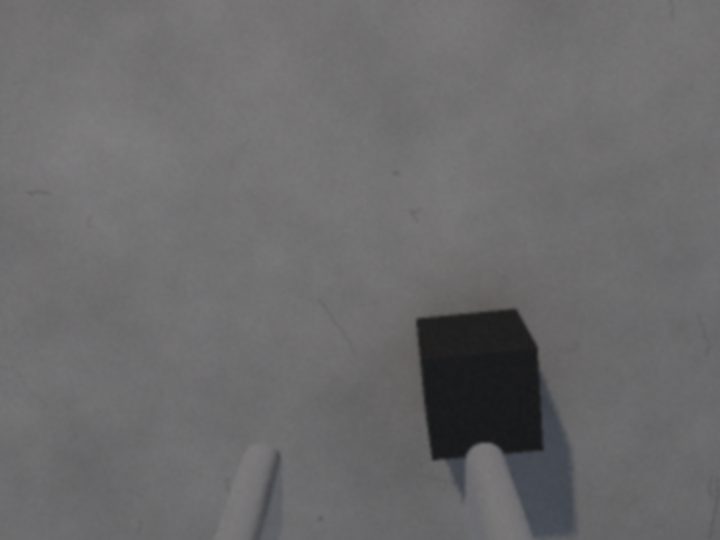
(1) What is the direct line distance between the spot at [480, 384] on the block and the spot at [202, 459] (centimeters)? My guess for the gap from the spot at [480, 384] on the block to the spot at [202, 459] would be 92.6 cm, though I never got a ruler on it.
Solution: 11 cm
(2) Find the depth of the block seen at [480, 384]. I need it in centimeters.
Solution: 22 cm
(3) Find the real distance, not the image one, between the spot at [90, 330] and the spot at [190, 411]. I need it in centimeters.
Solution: 4.5 cm
